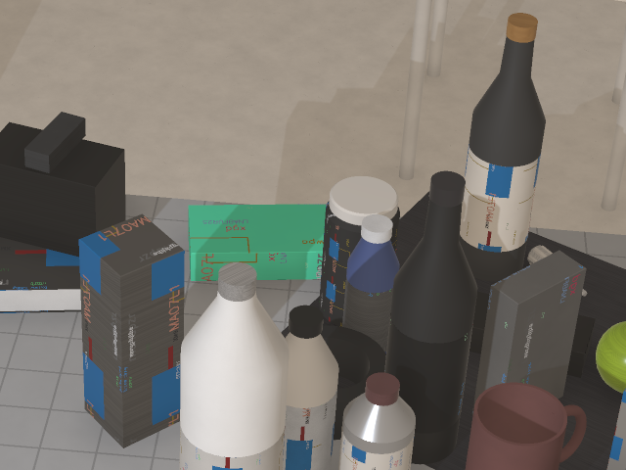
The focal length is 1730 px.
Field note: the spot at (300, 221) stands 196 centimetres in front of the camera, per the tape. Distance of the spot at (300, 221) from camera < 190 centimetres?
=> No
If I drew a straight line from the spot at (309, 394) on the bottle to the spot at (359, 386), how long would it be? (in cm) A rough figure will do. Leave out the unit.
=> 15
